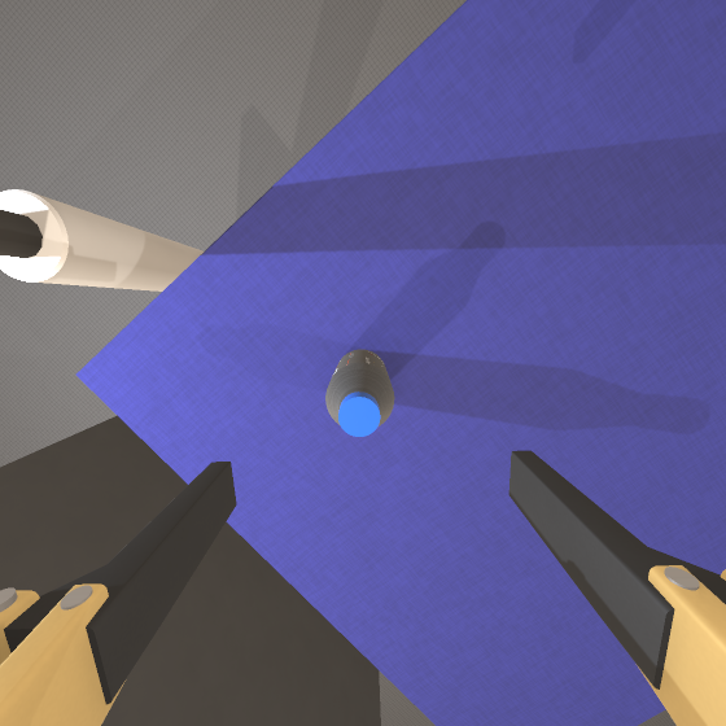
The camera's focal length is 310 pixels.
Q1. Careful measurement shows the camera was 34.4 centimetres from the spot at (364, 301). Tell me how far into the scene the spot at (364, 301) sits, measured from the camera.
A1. It's 34.4 centimetres away.

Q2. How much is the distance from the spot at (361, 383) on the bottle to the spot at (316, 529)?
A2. Straight line: 25.7 centimetres.

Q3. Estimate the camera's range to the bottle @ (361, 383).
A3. The depth is 24.1 centimetres.

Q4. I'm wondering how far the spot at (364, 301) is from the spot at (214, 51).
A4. I get 133.7 centimetres.

